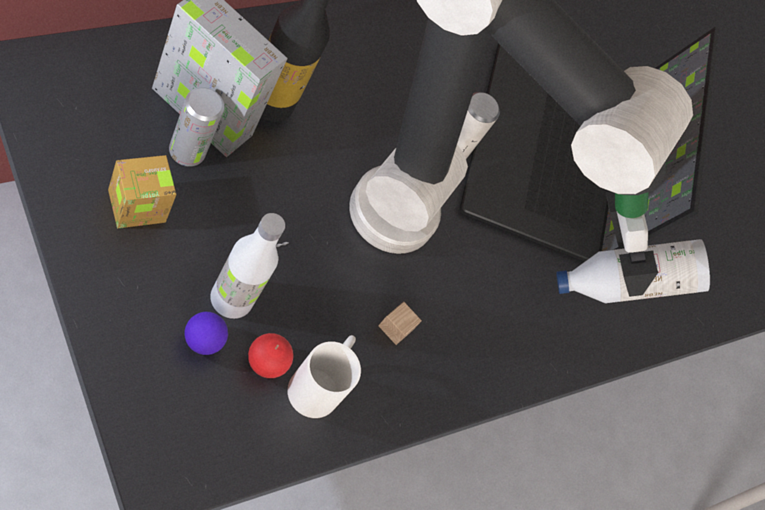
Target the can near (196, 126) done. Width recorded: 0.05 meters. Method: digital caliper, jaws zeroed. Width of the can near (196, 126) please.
0.05 meters.
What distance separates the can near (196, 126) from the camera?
Around 1.62 meters.
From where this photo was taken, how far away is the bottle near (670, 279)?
Around 1.56 meters.
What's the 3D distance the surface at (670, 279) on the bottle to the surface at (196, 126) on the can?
Around 0.65 meters.
